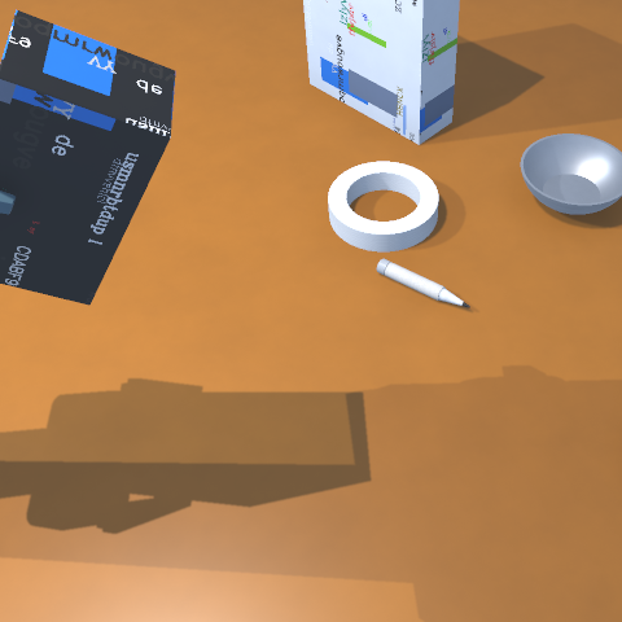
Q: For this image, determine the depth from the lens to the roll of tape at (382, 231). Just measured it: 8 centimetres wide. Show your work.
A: True size ~ 8.0 cm (given)
Opposite edges: (328, 206), (437, 206)
Size in pixels = 437 - 328 = 109 px
Focal length ~ 890 px
Depth = focal length * true size / size in pixels = 890 * 8.0 / 109 = 65.3 cm
